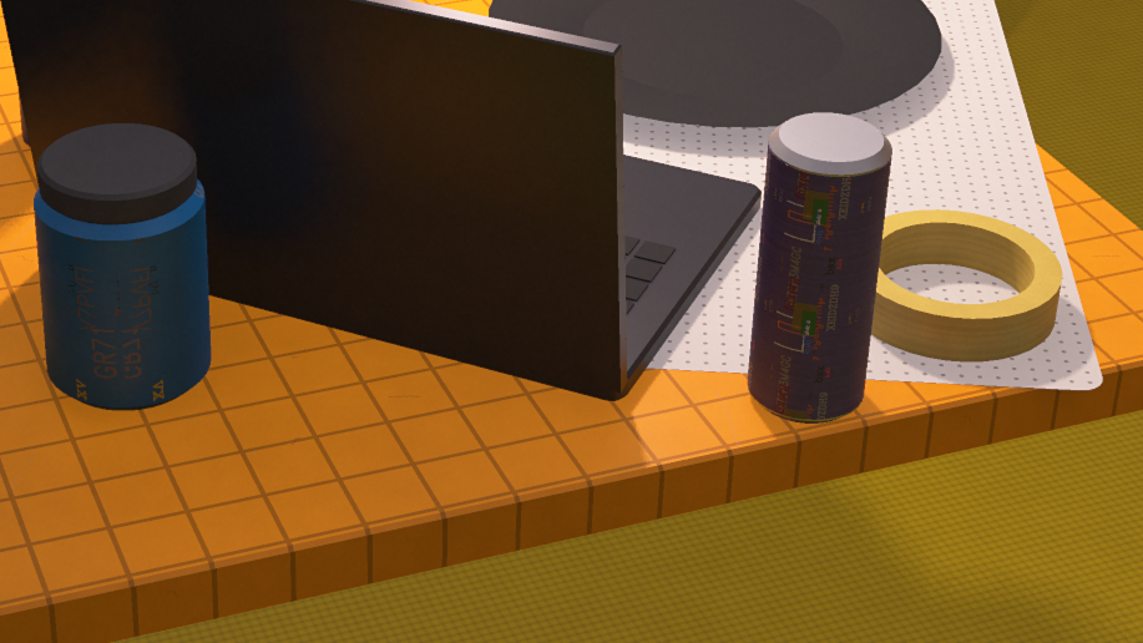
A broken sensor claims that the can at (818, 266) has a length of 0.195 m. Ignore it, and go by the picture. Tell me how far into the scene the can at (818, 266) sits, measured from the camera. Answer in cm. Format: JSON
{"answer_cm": 105}
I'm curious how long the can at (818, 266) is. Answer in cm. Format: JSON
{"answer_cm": 14}
